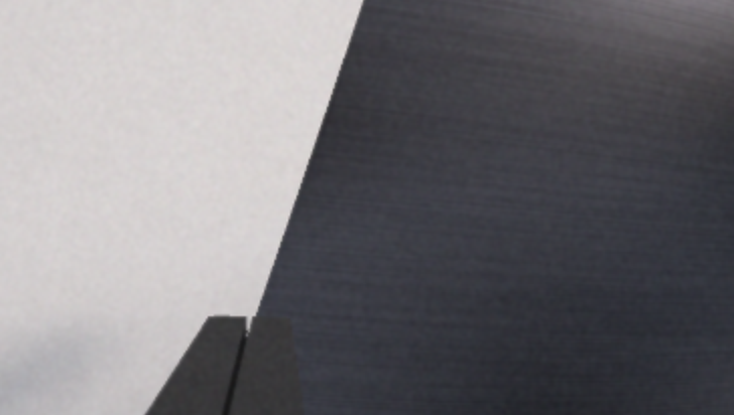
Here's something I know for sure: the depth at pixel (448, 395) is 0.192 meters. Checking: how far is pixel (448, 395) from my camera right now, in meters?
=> 0.192 meters
